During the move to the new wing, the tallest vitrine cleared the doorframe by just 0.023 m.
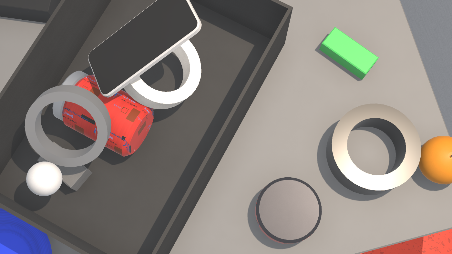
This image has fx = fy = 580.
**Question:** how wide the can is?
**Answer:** Approximately 0.09 m.

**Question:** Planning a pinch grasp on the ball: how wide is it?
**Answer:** Approximately 0.04 m.

